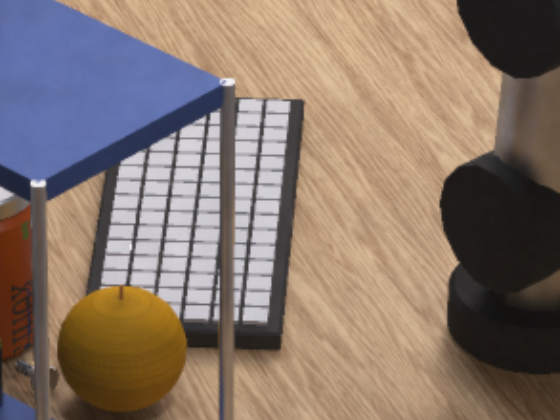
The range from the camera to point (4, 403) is 3.12 metres.
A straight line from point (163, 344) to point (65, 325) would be 0.06 metres long.
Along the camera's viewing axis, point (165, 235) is 3.3 metres out.
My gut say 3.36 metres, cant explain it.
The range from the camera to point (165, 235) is 3.3 metres.
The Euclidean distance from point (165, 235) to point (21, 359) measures 0.16 metres.
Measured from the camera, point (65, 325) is 3.12 metres away.
